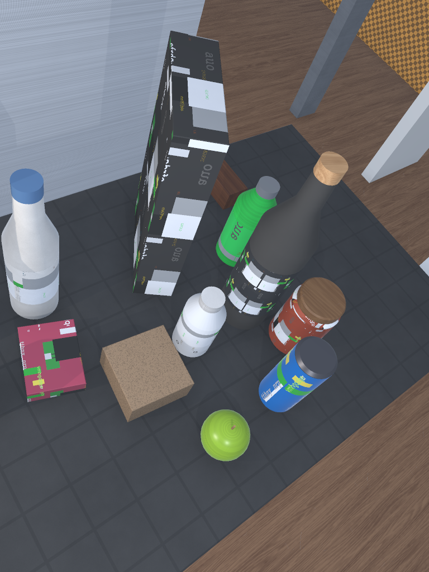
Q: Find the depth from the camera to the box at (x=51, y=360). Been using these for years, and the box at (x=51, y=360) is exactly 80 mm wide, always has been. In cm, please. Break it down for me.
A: Real size ≈ 8.0 cm (from the question)
Edges: (22, 364), (80, 355)
Apparent size = sqrt((80 - 22)^2 + (364 - 355)^2) = 59 px
Focal length ≈ 500 px
Distance = focal length * real size / apparent size = 500 * 8.0 / 59 = 67.8 cm
